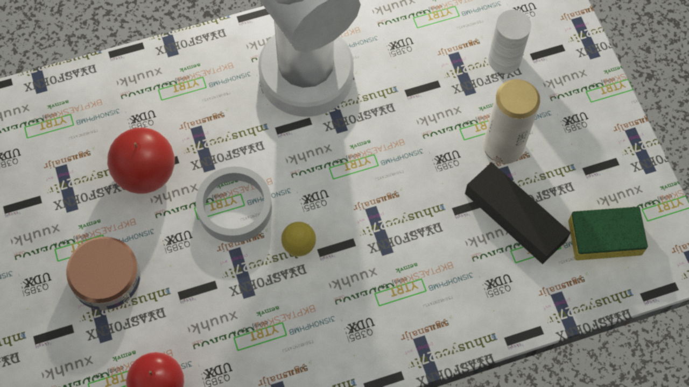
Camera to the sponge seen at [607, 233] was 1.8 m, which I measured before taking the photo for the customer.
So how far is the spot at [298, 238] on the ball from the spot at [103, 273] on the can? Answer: 0.3 m.
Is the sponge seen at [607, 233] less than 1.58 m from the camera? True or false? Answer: False.
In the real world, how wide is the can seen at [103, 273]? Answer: 0.11 m.
